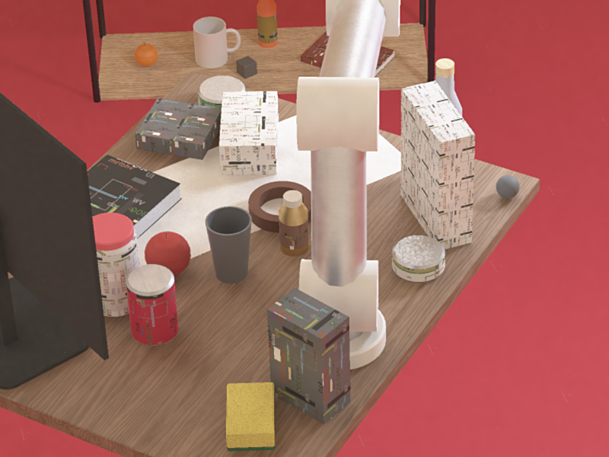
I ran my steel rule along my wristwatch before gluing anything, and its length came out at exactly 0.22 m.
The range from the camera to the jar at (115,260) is 3.18 m.
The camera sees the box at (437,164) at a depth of 3.26 m.
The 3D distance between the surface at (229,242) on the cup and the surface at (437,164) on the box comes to 0.35 m.
